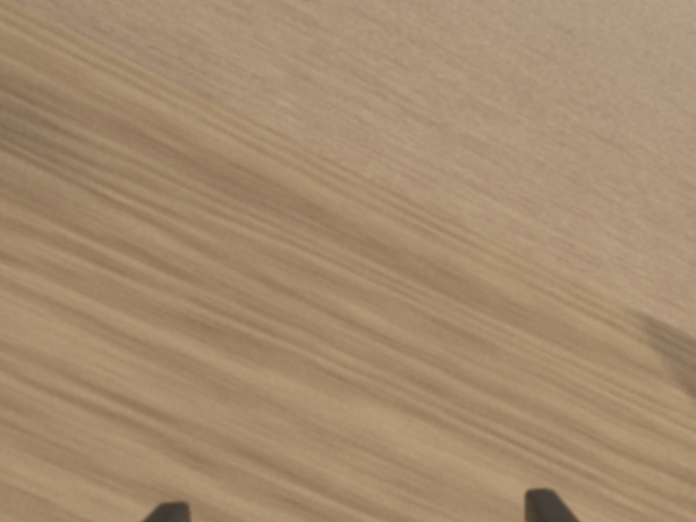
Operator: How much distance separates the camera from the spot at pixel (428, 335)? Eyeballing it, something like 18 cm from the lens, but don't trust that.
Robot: 28.2 cm
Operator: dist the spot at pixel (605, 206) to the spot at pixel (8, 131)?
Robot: 190.7 cm
